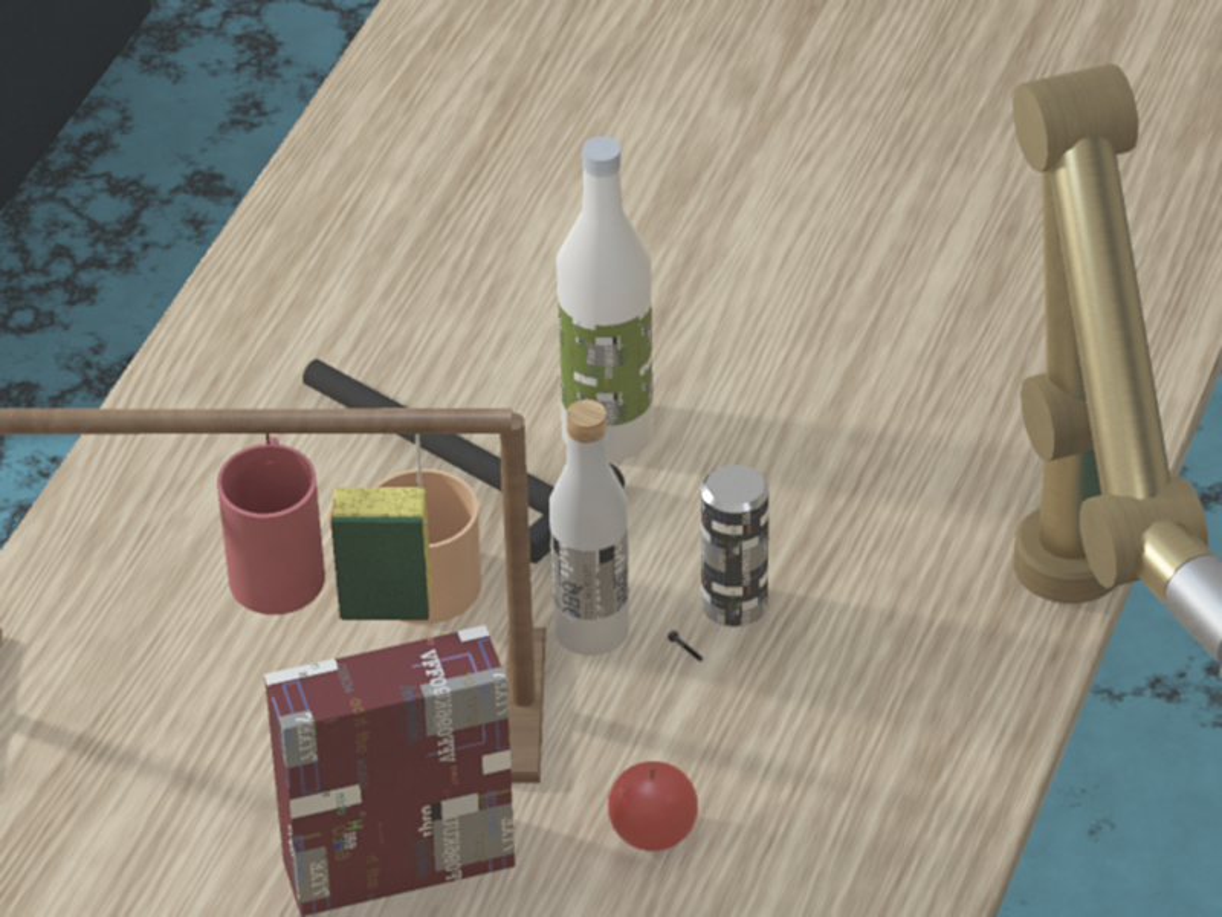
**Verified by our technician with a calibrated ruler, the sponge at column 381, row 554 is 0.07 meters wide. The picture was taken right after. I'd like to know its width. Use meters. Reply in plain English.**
Edge to edge, the sponge at column 381, row 554 spans 0.07 meters.

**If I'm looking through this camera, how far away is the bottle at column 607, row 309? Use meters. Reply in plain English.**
Seen from the camera, the bottle at column 607, row 309 lies at a depth of 3.42 meters.

